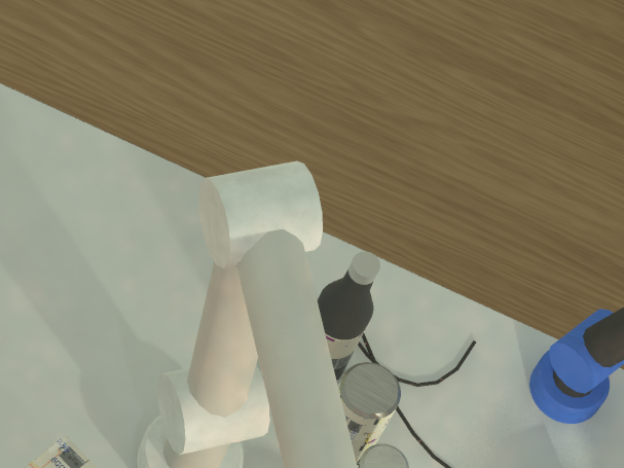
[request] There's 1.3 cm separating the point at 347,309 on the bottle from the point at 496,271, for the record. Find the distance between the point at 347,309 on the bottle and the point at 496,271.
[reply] I think there's been a mix-up: it looks like 1.33 meters, not 1.3 cm.
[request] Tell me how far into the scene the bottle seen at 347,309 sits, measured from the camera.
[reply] 2.75 meters
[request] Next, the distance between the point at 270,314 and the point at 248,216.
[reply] 0.09 meters
